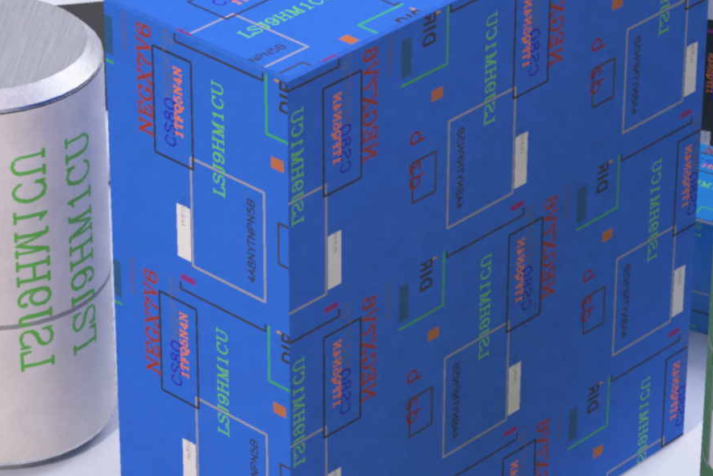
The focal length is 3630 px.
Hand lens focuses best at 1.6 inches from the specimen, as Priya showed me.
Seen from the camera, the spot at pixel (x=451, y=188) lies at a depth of 36.3 inches.
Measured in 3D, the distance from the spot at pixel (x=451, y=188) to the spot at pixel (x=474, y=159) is 0.4 inches.
